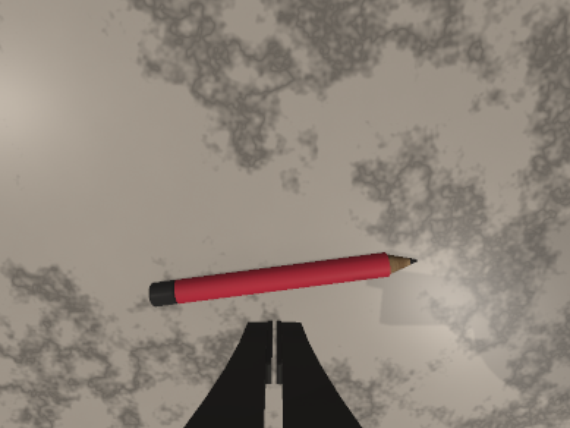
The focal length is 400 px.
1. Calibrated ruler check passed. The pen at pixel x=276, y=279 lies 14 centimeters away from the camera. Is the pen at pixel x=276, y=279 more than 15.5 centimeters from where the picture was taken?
no
